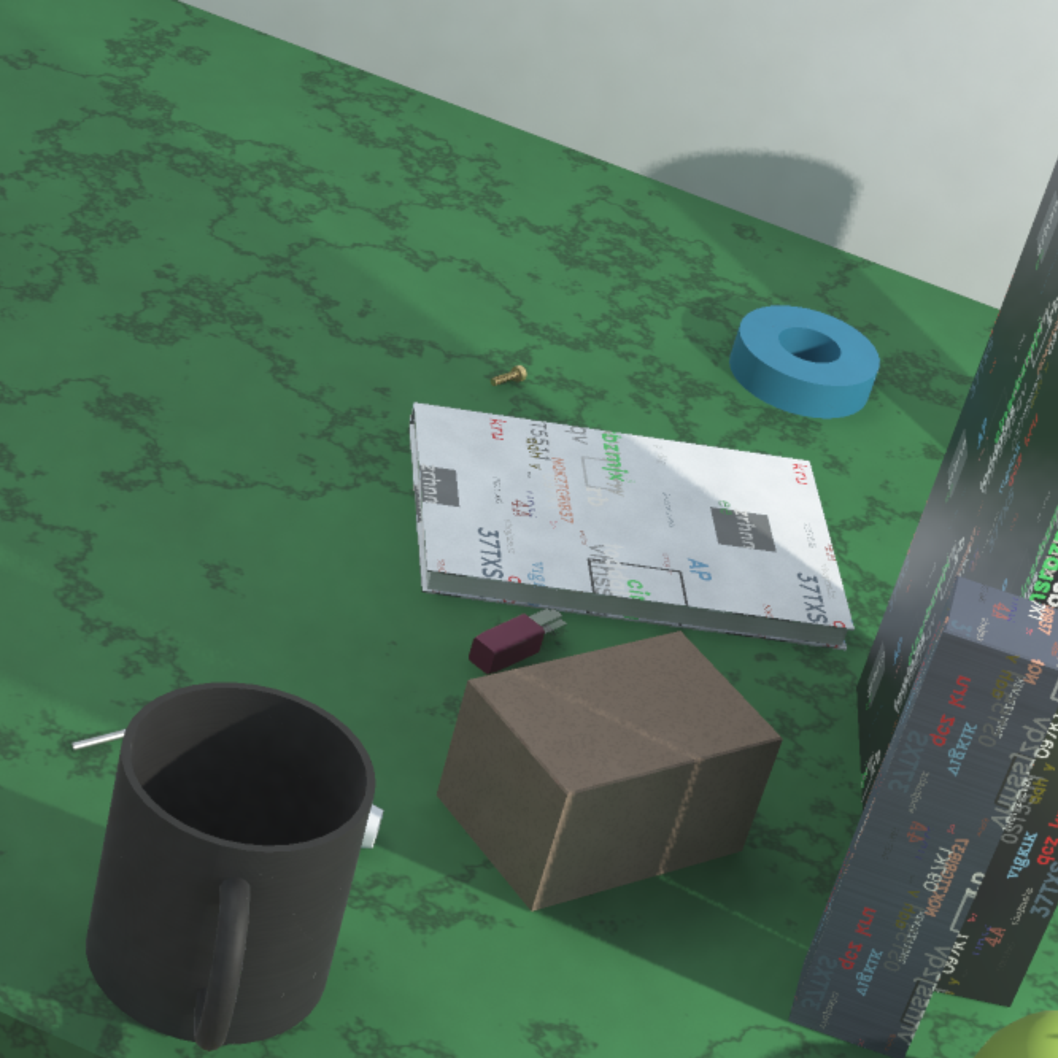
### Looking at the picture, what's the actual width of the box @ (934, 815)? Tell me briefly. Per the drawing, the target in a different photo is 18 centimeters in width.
Just about 4.6 centimeters.

